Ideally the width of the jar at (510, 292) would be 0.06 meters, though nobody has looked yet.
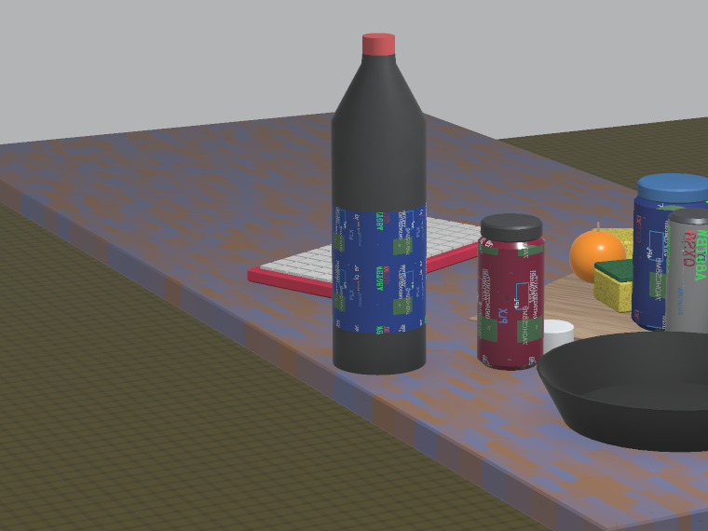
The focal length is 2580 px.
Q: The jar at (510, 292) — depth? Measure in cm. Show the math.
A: Real size ≈ 6.2 cm
Edge pixels: (477, 292), (543, 292)
Size in pixels = 543 - 477 = 66 px
Distance = focal length × real size / size in pixels = 2580 × 6.2 / 66 = 242.4 cm
